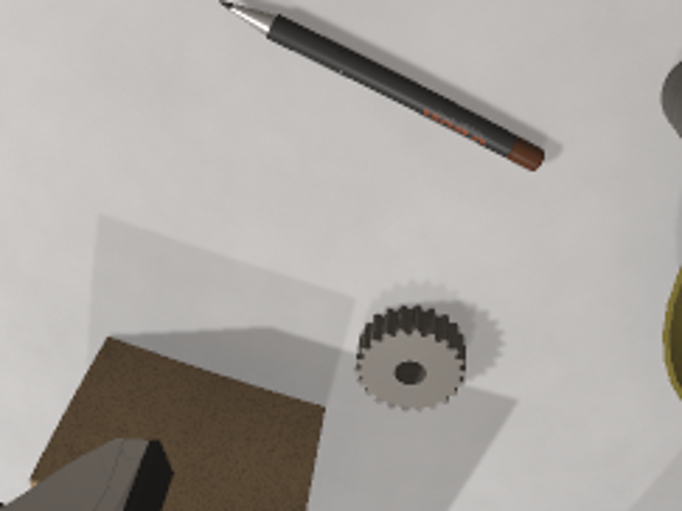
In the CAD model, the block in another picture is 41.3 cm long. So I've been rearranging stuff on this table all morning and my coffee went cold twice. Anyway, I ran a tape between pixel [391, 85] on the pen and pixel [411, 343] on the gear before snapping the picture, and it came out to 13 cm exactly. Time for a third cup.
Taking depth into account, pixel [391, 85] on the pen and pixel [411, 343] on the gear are 13 cm apart.
